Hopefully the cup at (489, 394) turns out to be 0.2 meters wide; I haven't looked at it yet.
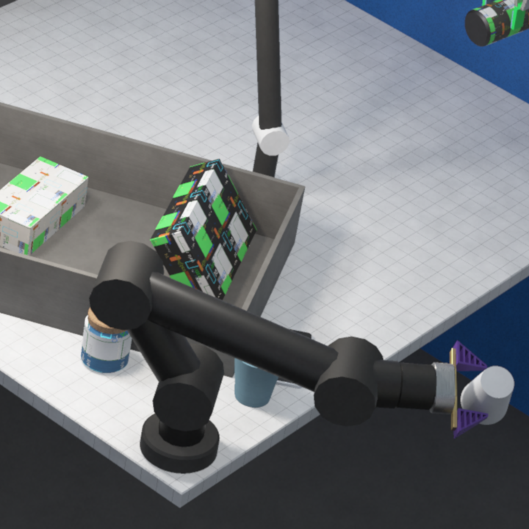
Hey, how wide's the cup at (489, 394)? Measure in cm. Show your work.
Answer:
Depth ≈ 376.2 cm
Edge pixels: (475, 411), (510, 375)
Span in the image = sqrt((510 - 475)^2 + (411 - 375)^2) = 50 px
Focal length ≈ 2560 px
Physical span = depth * span in the image / focal length = 376.2 * 50 / 2560 = 7.3 cm
